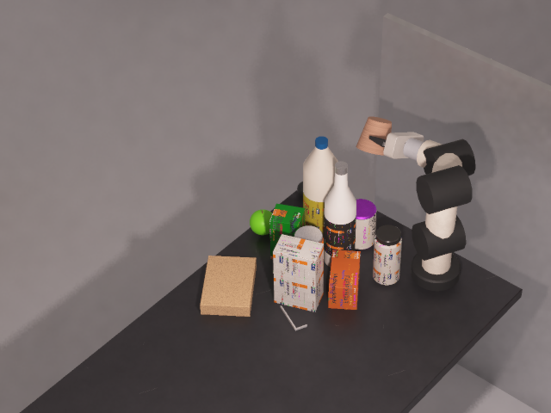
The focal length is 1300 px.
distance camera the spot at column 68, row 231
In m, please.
4.41 metres

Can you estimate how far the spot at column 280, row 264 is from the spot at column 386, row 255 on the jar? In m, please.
0.26 metres

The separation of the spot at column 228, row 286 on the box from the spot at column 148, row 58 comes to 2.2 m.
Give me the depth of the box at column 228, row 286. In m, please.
3.06 metres

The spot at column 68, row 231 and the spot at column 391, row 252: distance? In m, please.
1.66 metres

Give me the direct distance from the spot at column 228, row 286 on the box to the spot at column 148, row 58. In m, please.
2.2 metres

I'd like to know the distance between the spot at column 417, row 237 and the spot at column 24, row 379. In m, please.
1.46 metres

